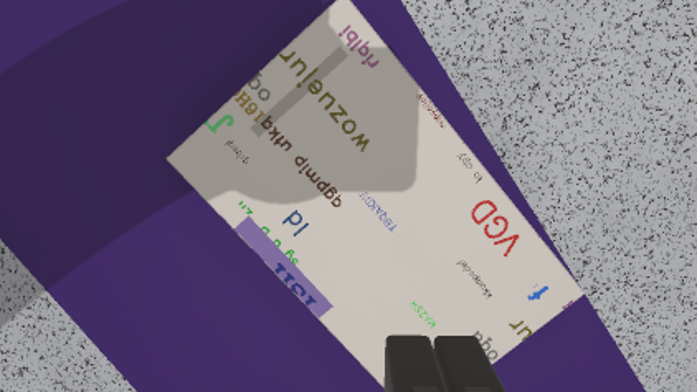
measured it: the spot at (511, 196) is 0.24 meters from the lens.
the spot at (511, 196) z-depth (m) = 0.24
